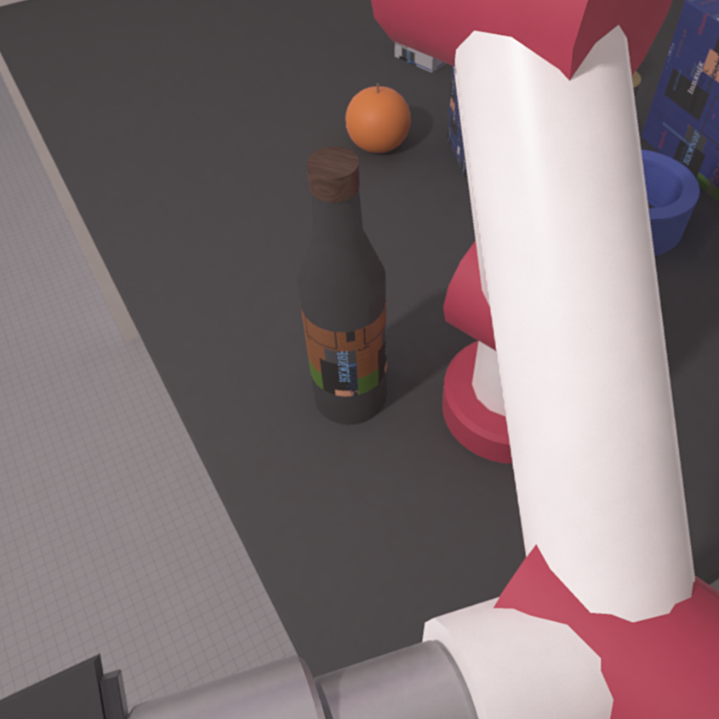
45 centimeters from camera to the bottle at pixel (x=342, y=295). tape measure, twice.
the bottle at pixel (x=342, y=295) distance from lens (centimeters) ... 45
